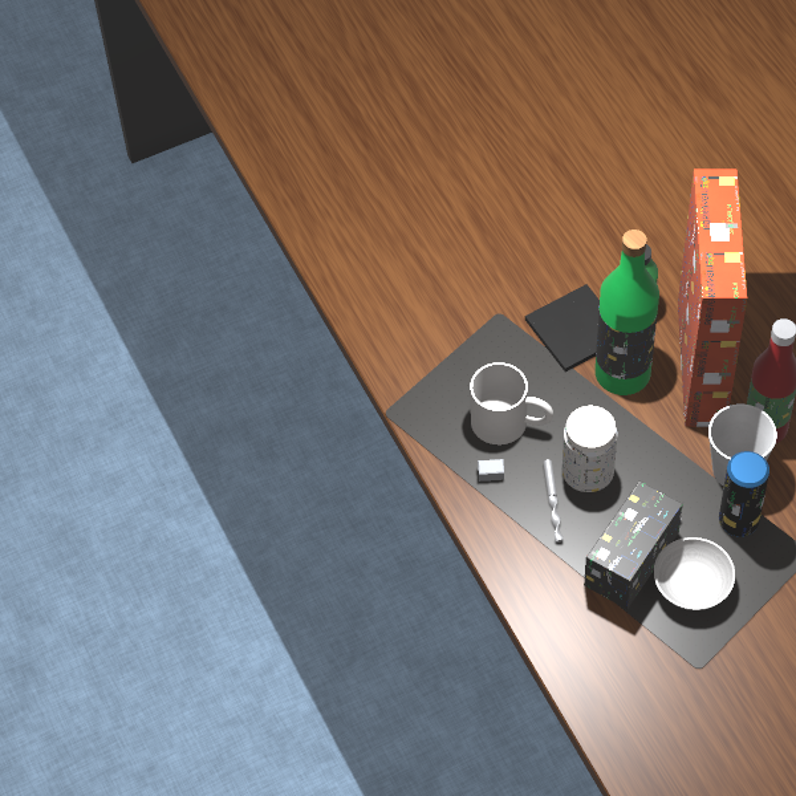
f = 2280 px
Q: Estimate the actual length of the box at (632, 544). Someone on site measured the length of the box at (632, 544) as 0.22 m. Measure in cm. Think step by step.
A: True size ≈ 22.0 cm (from the question)
So the length is 22.0 cm.
